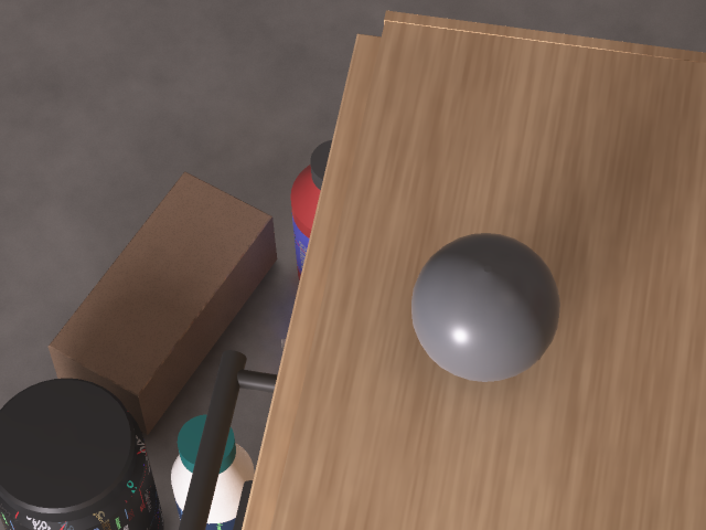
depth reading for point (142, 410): 1.211 meters
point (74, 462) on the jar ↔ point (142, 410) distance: 0.121 meters
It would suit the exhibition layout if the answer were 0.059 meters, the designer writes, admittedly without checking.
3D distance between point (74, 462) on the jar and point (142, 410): 0.121 meters
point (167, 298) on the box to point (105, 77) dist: 0.215 meters
